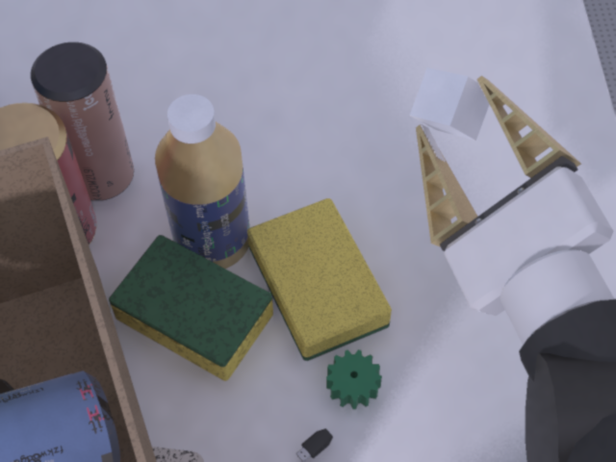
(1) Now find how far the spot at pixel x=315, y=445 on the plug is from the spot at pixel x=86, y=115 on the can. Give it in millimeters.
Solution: Approximately 278 mm
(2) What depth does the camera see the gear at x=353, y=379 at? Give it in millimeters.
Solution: Approximately 737 mm
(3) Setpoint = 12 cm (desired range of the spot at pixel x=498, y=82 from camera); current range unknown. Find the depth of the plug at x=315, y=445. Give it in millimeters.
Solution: Approximately 724 mm
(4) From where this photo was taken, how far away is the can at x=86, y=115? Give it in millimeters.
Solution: Approximately 740 mm
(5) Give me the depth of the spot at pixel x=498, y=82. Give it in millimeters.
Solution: Approximately 893 mm
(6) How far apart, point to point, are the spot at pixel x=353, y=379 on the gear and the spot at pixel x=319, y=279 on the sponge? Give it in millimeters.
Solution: Approximately 78 mm
